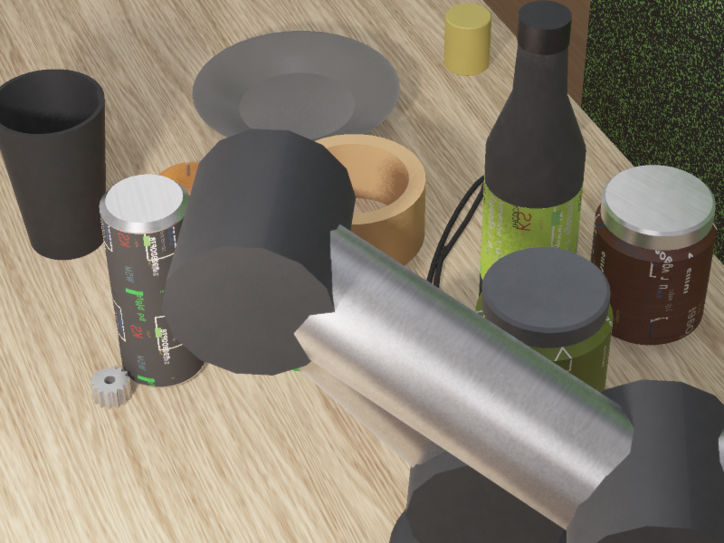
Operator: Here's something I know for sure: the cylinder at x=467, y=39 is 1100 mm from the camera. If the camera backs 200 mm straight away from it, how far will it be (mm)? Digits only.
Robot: 1300
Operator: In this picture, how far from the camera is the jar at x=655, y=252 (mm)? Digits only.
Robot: 879
